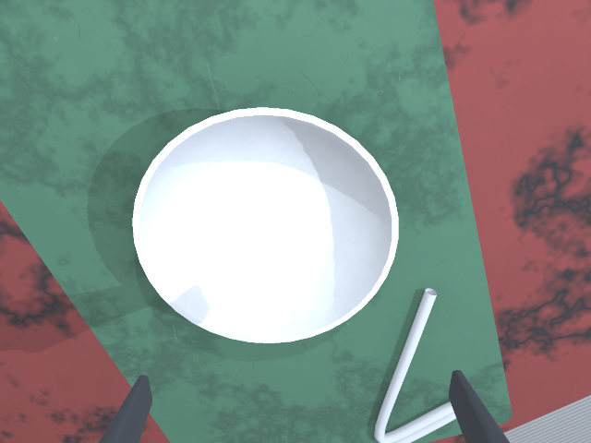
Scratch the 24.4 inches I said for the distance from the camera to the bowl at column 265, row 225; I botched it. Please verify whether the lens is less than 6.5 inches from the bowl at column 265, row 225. Nope
